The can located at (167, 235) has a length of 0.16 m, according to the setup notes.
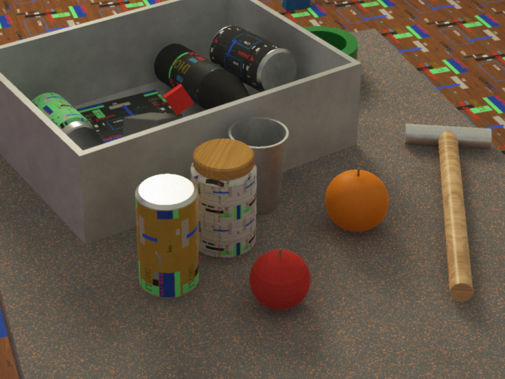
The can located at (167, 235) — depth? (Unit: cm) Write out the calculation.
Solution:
Actual span = 16.0 cm (your figure)
Edges: (166, 174), (168, 298)
Apparent span = sqrt((168 - 166)^2 + (298 - 174)^2) = 124 px
Focal length ≈ 1200 px
Distance = focal length * actual span / apparent span = 1200 * 16.0 / 124 = 154.8 cm
